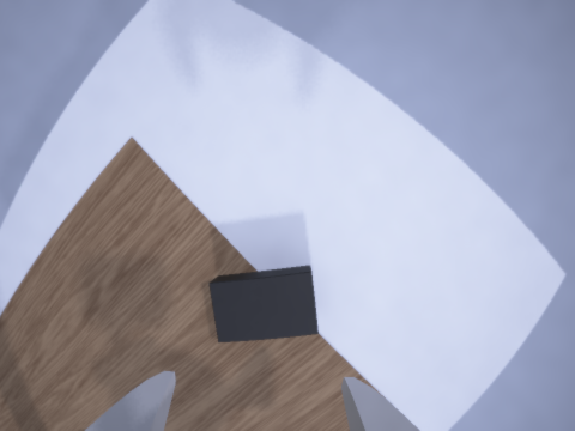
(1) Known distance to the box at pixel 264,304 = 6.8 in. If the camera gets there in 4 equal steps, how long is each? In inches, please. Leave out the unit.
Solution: 1.7
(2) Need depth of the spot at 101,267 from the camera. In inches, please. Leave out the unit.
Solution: 7.9
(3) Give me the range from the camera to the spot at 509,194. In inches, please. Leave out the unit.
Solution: 33.6
